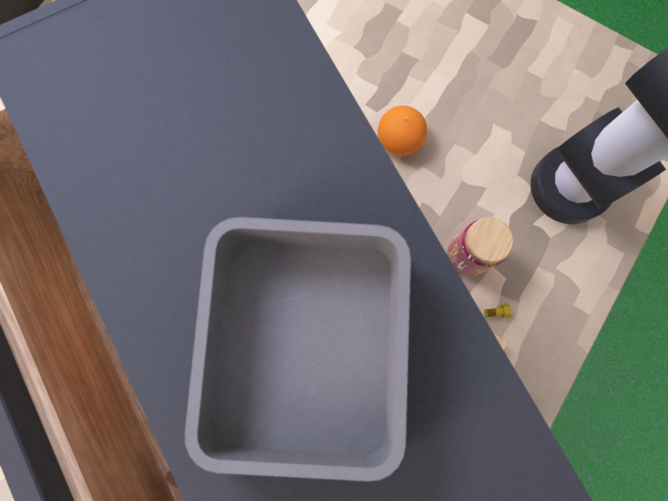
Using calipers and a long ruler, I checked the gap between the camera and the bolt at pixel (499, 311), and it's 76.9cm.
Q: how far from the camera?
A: The answer is 76.9cm.
